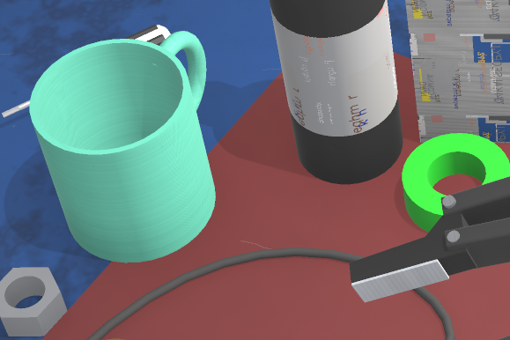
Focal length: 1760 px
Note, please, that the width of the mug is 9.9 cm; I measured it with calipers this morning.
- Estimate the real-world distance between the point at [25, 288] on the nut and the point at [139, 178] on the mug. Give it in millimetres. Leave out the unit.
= 114
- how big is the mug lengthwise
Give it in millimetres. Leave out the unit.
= 147
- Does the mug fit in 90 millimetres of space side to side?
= no
